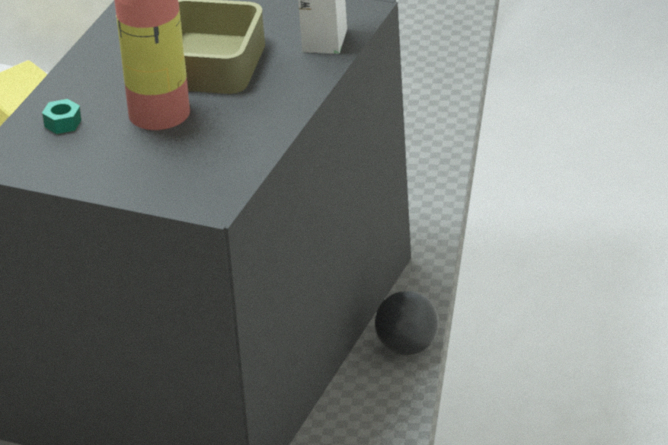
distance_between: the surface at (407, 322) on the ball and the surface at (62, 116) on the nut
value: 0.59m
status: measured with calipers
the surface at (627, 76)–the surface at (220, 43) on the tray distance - 2.36m
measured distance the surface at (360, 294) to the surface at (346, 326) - 0.06m
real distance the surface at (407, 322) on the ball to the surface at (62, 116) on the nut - 0.59m
